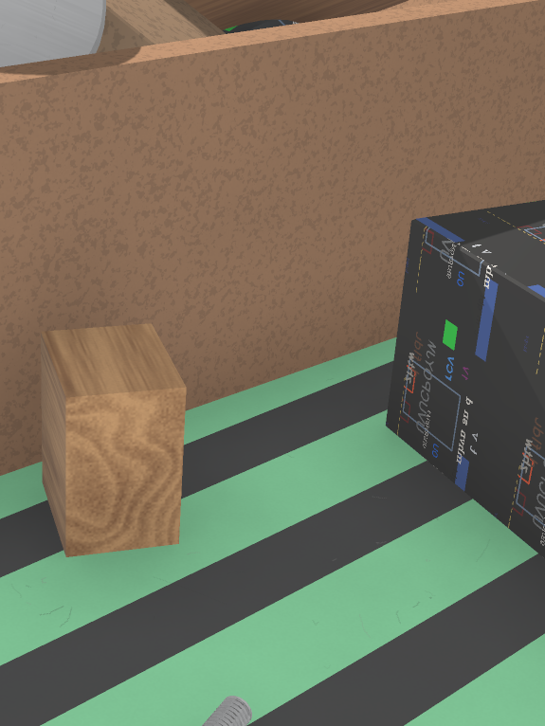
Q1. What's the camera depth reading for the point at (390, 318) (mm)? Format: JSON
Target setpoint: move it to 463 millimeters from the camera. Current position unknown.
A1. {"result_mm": 513}

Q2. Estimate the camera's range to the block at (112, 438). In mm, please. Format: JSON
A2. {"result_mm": 365}

